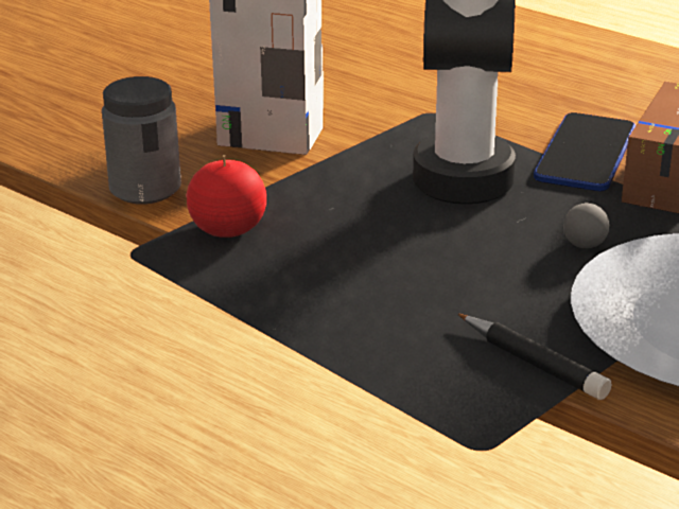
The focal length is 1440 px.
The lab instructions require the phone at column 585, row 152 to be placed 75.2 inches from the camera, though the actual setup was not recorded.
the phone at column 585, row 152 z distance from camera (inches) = 57.2
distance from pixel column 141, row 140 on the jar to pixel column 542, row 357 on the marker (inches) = 17.5
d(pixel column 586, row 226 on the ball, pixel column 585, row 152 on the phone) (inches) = 7.6
